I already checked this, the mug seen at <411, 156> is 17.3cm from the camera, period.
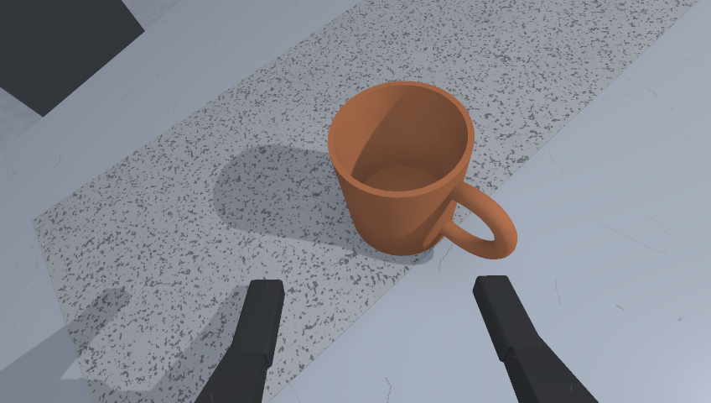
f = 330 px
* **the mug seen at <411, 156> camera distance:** 17.3cm.
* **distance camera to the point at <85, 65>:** 110.3cm.
